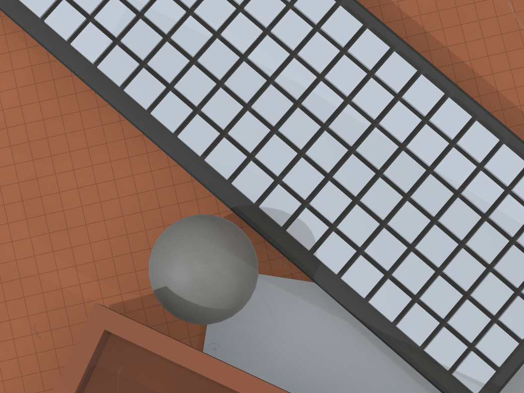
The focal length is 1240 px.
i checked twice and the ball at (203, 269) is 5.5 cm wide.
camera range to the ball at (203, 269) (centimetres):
60.9
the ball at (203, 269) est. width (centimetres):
5.5
